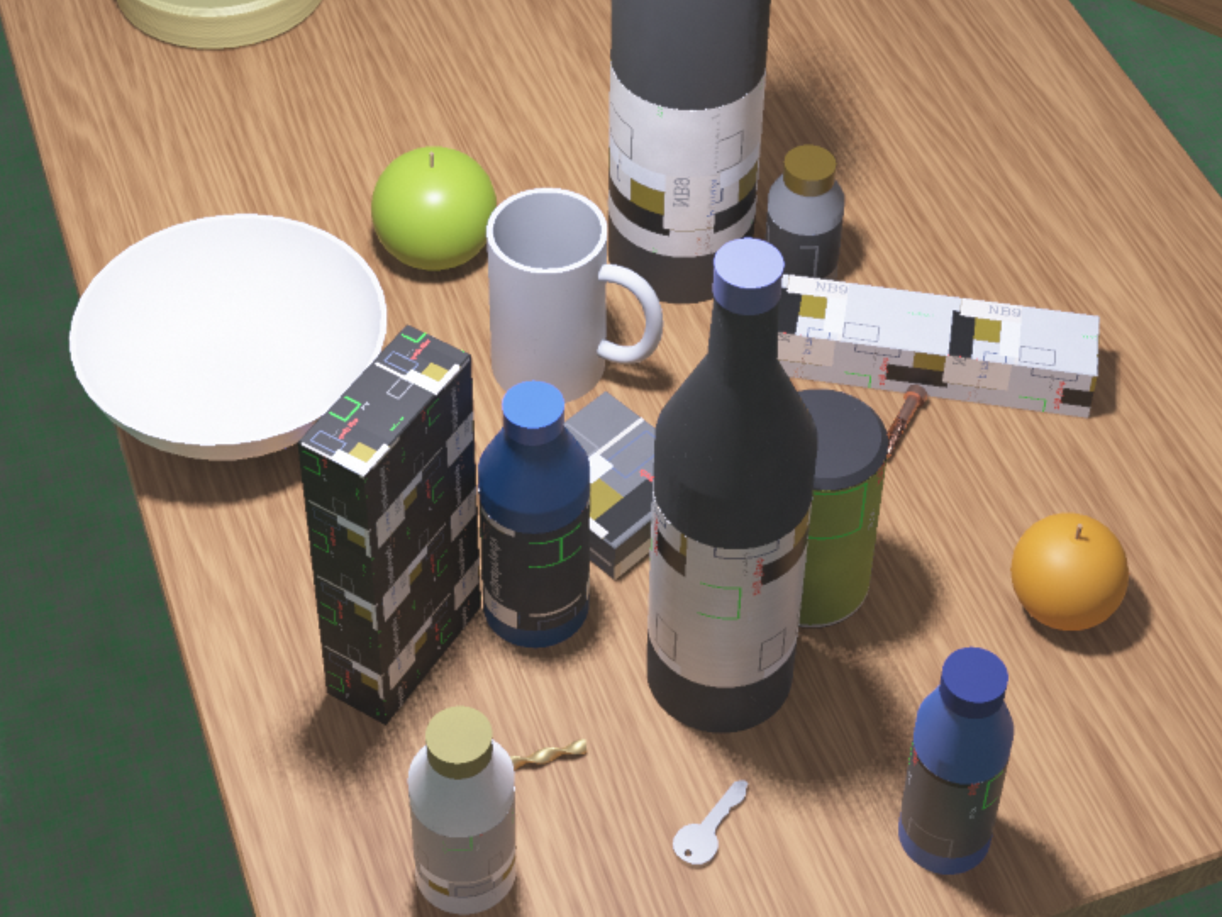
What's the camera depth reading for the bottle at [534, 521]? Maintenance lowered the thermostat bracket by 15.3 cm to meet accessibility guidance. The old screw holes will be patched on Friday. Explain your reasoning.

Real size ≈ 5.4 cm
Endpoints: (480, 514), (588, 514)
Apparent size = 588 - 480 = 108 px
Focal length ≈ 2450 px
Depth = focal length * real size / apparent size = 2450 * 5.4 / 108 = 122.5 cm
